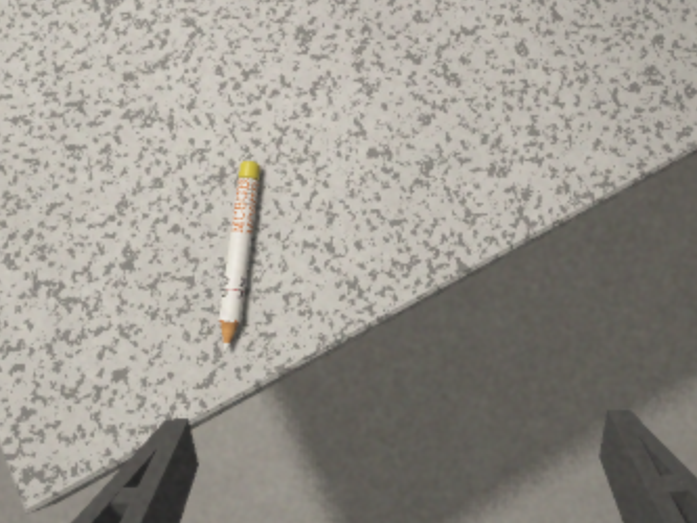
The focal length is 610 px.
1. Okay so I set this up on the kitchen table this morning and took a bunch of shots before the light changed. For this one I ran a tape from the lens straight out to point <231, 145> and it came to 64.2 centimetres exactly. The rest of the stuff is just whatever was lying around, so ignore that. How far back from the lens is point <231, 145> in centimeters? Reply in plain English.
The stated value is 64.2 centimetres.
